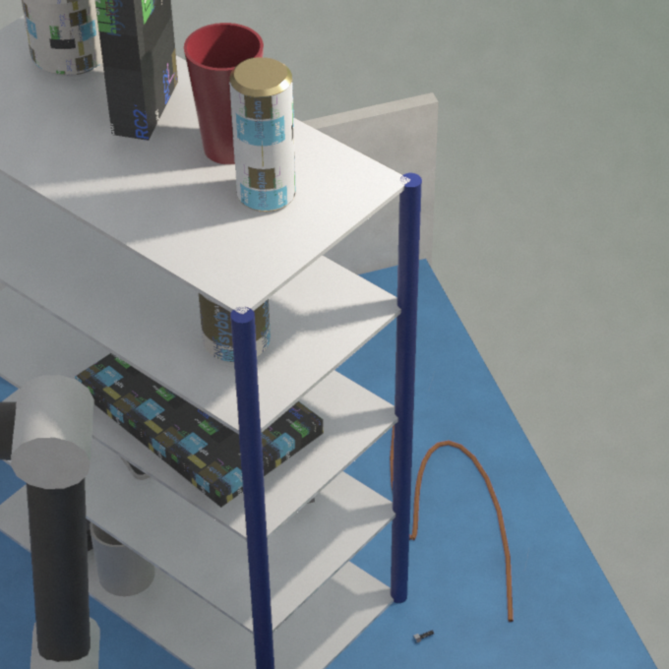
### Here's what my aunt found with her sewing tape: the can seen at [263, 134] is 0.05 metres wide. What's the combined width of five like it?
0.25 metres

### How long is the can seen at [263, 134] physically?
0.13 metres

